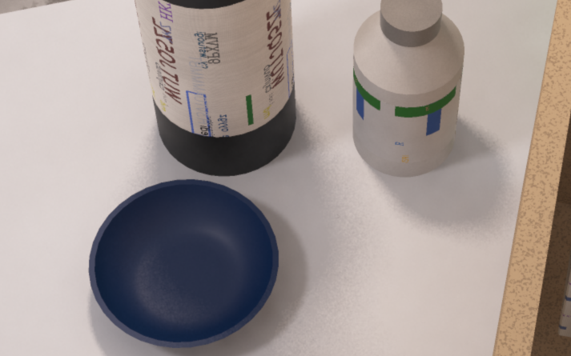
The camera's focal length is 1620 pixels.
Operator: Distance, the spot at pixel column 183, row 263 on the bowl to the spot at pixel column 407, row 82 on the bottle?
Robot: The spot at pixel column 183, row 263 on the bowl and the spot at pixel column 407, row 82 on the bottle are 151 mm apart.
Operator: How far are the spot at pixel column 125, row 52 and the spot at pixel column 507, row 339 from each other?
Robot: Going straight from the spot at pixel column 125, row 52 to the spot at pixel column 507, row 339 covers 398 mm.
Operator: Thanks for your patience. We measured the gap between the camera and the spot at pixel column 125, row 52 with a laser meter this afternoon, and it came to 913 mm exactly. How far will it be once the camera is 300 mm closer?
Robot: That would be 613 mm.
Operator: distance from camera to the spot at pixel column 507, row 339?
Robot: The depth of the spot at pixel column 507, row 339 is 576 mm.
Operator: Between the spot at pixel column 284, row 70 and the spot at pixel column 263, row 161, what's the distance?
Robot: Measured point to point, the spot at pixel column 284, row 70 and the spot at pixel column 263, row 161 are 68 mm apart.
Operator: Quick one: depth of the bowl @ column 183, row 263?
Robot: The range from the camera to the bowl @ column 183, row 263 is 839 mm.
